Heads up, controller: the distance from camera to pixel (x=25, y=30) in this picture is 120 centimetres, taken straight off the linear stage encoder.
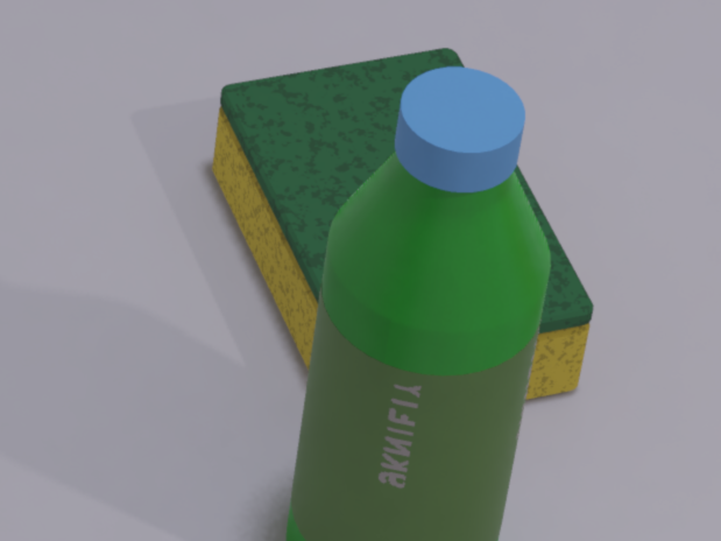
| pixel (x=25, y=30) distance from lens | 120 centimetres |
